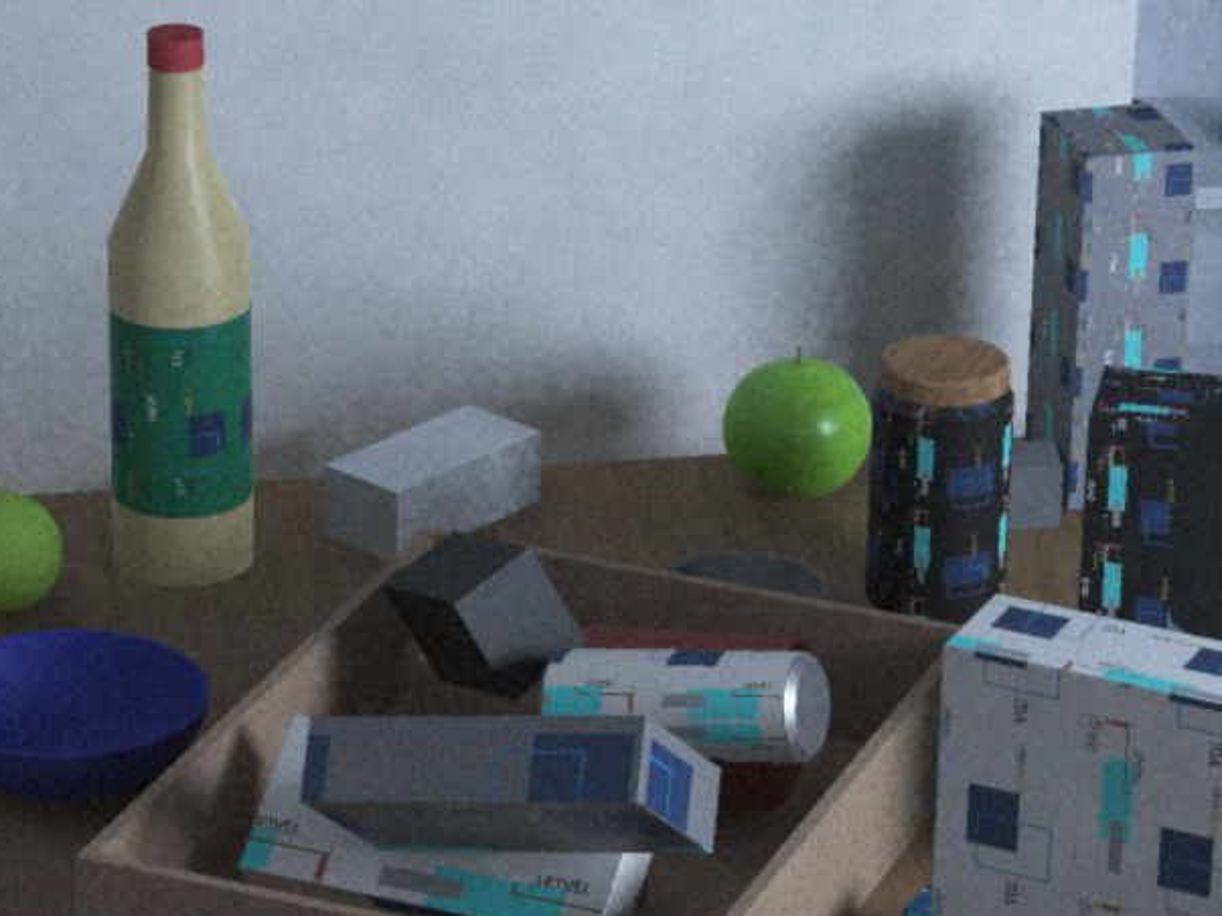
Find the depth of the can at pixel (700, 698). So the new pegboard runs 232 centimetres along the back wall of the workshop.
271 centimetres
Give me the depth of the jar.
296 centimetres
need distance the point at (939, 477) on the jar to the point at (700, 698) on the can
31 centimetres
